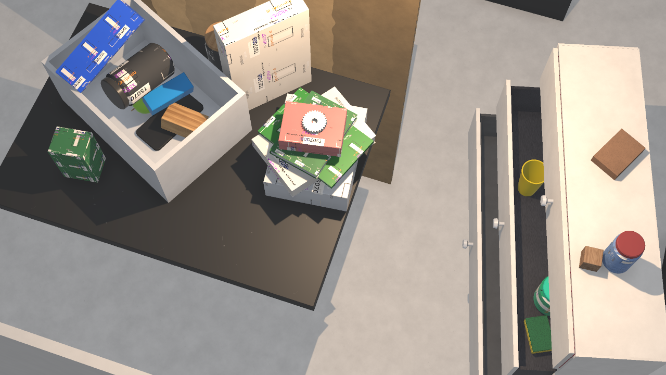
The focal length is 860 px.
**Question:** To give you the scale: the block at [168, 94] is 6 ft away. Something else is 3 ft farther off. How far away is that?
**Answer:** 9 ft

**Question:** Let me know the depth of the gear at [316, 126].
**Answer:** ~6 ft

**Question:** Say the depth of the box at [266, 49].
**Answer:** ~6 ft

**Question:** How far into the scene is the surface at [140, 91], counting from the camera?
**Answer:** ~6 ft

